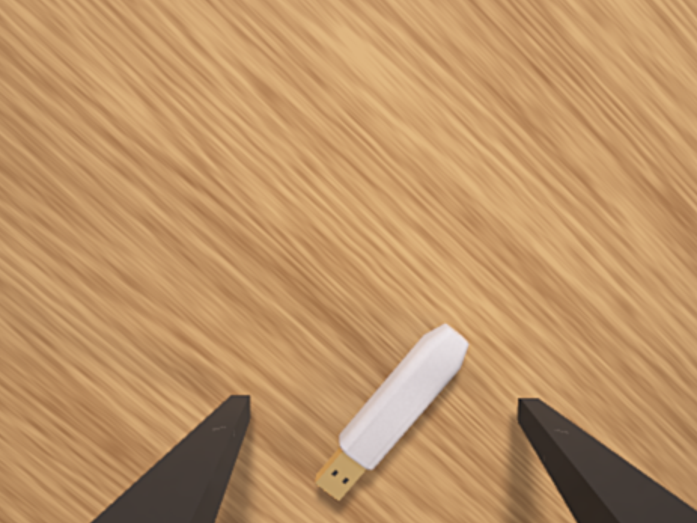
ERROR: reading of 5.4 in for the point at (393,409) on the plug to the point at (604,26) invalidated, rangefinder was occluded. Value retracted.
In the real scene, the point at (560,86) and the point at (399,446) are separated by 4 in, point to point.
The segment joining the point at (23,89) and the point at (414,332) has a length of 4.5 in.
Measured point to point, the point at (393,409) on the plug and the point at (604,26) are 4.2 in apart.
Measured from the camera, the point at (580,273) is 6.3 in away.
